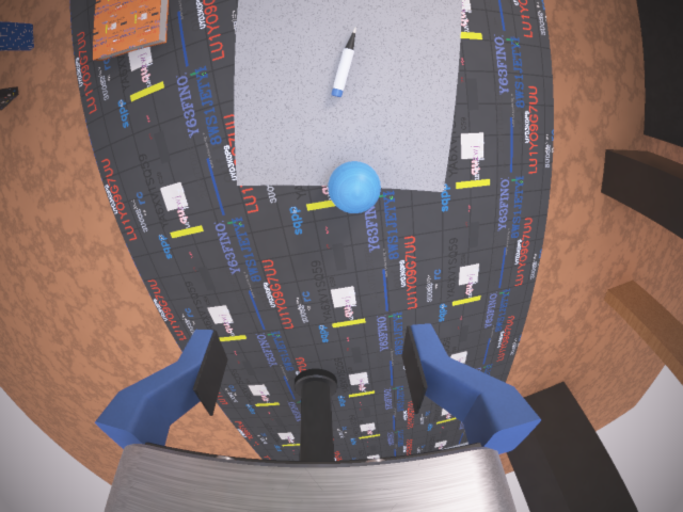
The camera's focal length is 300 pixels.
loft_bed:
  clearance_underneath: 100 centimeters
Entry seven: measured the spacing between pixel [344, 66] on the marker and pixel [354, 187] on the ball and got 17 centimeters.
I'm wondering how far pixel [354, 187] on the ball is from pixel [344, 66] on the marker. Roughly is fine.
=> Straight line: 17 centimeters.
